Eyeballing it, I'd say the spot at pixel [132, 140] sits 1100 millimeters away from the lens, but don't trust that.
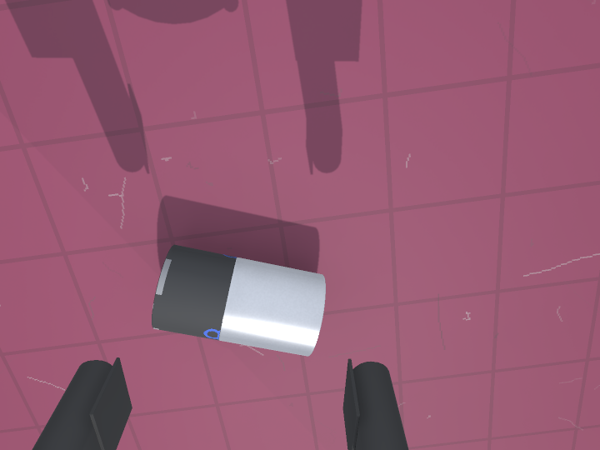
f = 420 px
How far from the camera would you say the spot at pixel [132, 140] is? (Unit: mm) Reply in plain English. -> The depth of the spot at pixel [132, 140] is 160 millimeters.
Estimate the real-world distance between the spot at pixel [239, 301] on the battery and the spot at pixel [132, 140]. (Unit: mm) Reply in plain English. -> Going straight from the spot at pixel [239, 301] on the battery to the spot at pixel [132, 140] covers 73 millimeters.
